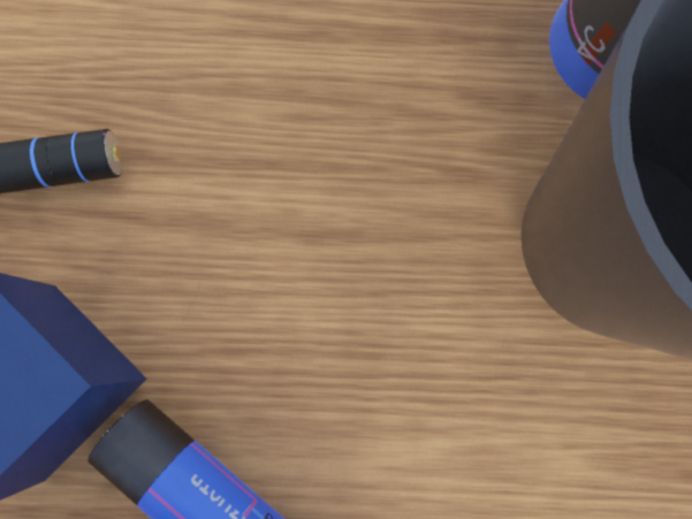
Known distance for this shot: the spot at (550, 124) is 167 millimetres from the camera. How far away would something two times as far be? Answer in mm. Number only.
334
